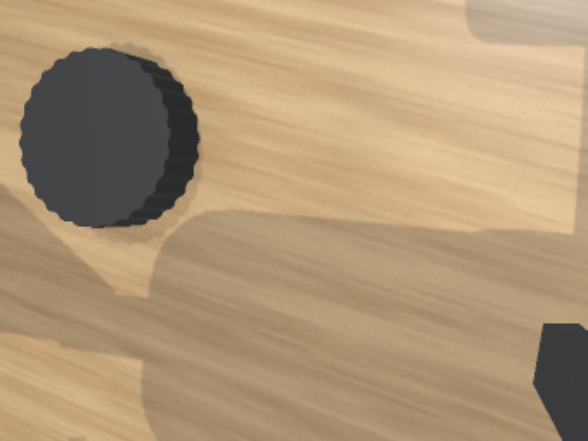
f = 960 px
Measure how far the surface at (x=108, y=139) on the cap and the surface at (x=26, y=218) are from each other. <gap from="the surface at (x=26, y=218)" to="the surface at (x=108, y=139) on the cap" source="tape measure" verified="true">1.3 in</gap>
1.3 in.
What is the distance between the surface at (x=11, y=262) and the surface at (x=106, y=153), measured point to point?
1.5 in.
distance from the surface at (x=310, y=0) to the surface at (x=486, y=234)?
2 in.
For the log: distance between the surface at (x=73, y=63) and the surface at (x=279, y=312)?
2.3 in.
